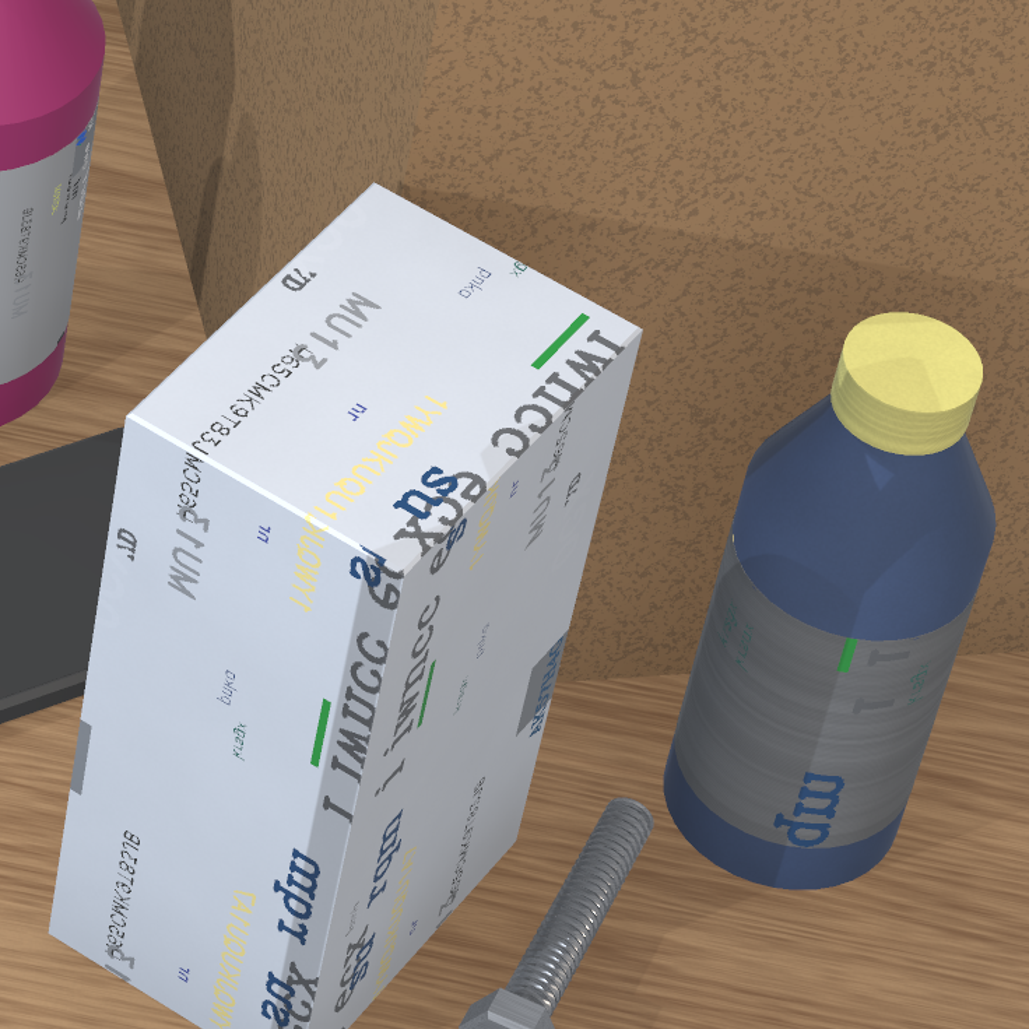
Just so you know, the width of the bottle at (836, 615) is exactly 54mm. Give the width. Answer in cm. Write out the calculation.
Real size ≈ 5.4 cm (from the question)
No estimate is needed, so the answer is 5.4 cm.
